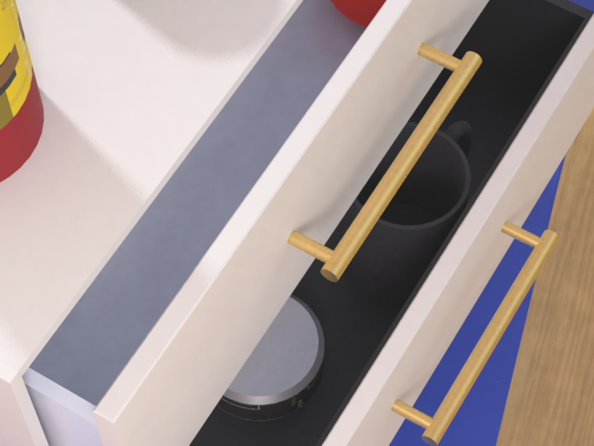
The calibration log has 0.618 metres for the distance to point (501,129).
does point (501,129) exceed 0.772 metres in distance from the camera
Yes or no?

No.

